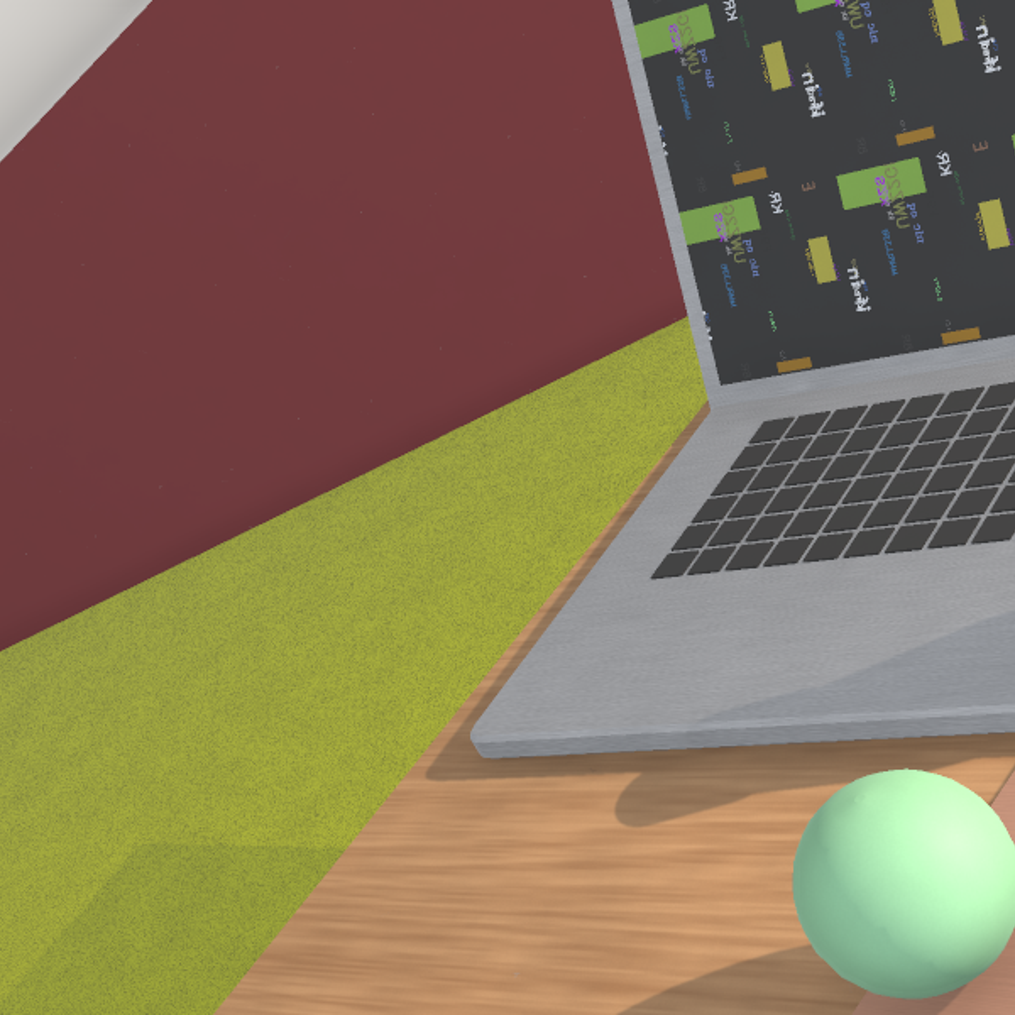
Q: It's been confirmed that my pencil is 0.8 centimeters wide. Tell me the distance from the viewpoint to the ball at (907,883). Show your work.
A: Actual size ≈ 6.5 cm
Edge pixels: (826, 802), (989, 965)
Apparent size = √((989 − 826)² + (965 − 802)²) = 231 px
Focal length ≈ 2480 px
Distance from the camera = focal length × actual size ÷ apparent size = 2480 × 6.5 ÷ 231 = 69.8 cm
